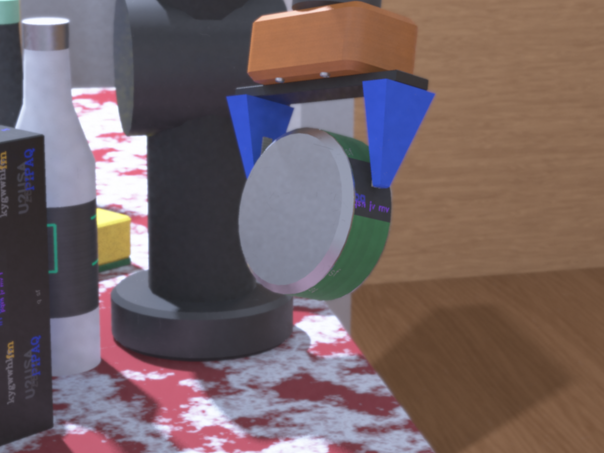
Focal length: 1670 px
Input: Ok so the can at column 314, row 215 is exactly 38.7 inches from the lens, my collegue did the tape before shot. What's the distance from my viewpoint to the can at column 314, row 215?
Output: 38.7 inches
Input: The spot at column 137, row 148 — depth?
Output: 85.1 inches
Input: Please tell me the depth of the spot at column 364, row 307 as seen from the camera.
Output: 195.9 inches
